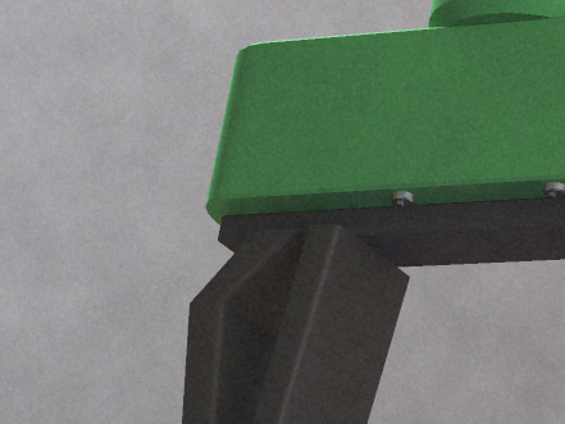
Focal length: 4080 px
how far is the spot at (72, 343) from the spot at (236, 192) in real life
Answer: 249.7 cm
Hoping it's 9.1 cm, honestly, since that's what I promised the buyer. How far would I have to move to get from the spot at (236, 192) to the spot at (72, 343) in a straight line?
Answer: 249.7 cm
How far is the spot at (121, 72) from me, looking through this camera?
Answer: 325.6 cm
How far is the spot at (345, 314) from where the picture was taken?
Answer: 79.6 cm
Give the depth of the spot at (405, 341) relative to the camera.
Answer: 339.1 cm
